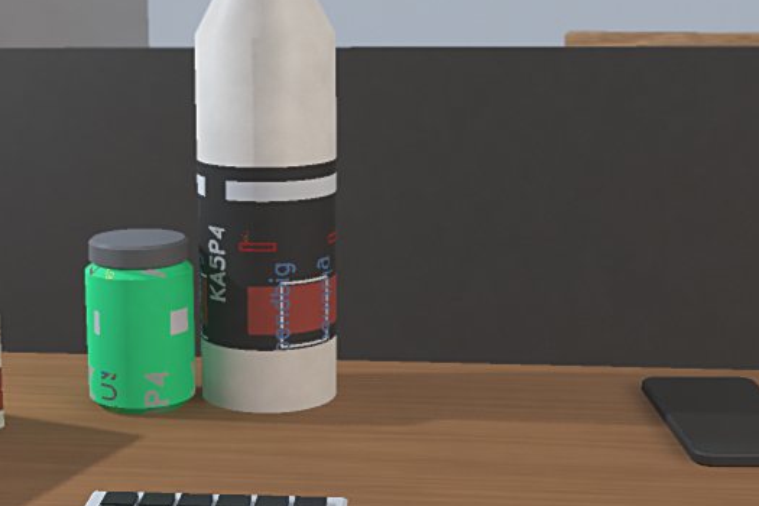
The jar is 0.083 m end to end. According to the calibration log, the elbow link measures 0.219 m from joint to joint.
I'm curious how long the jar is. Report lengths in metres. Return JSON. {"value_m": 0.083}
